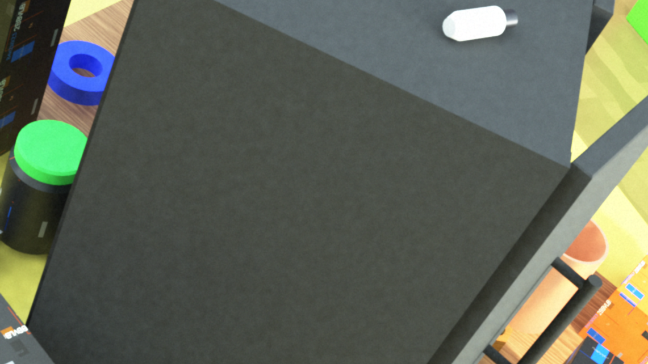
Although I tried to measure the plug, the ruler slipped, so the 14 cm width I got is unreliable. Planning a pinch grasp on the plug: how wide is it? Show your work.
Distance from the camera ~ 68.6 cm
Endpoints: (478, 8), (482, 37)
Span in pixels = sqrt((482 - 478)**2 + (37 - 8)**2) = 29 px
Focal length ~ 1250 px
Physical span = distance from the camera * span in pixels / focal length = 68.6 * 29 / 1250 = 1.6 cm
